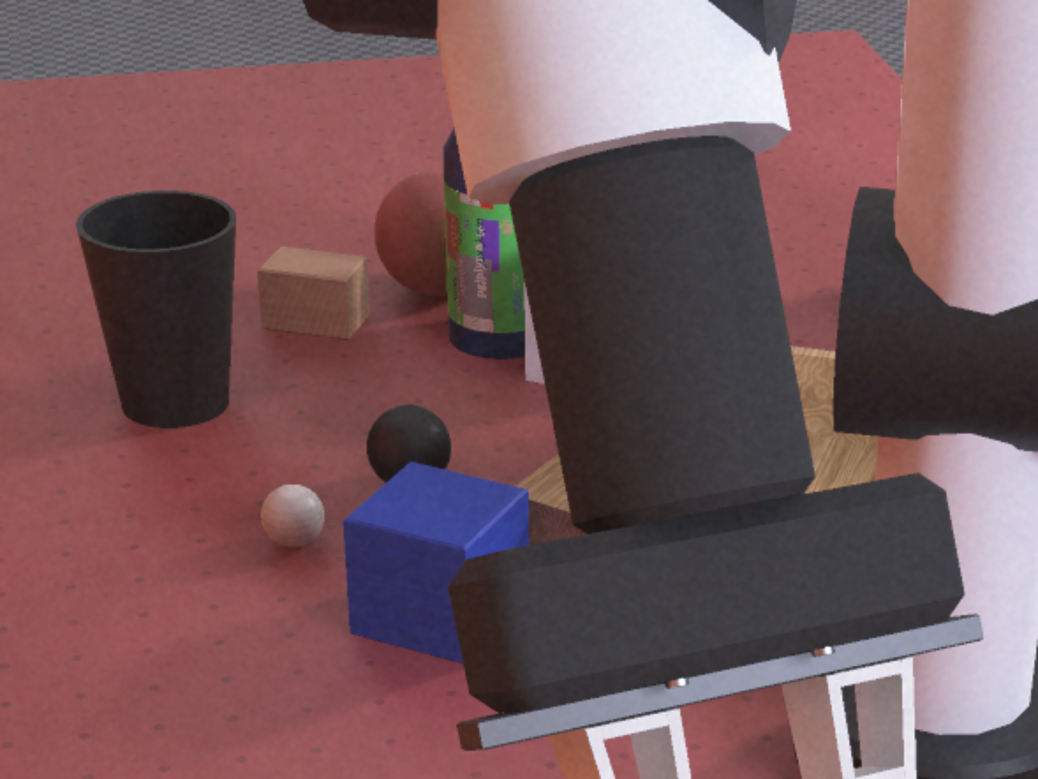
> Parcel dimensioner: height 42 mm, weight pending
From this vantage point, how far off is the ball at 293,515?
Around 1097 mm
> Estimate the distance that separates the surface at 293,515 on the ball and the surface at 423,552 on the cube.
Around 109 mm
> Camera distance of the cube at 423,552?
Around 1014 mm
